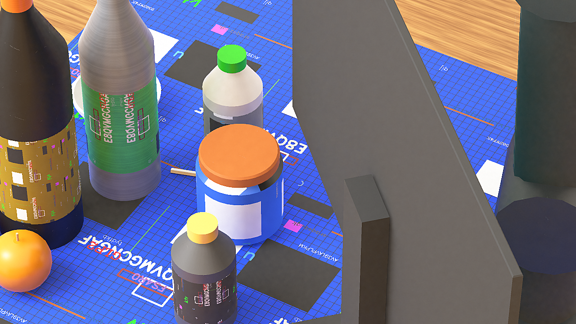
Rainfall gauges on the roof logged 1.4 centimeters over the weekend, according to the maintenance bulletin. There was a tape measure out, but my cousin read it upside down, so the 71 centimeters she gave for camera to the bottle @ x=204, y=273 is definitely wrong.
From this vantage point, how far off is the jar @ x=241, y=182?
~221 centimeters.

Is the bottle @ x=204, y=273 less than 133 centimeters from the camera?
No.

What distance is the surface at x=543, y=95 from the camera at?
~195 centimeters.

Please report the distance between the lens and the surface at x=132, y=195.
~232 centimeters.

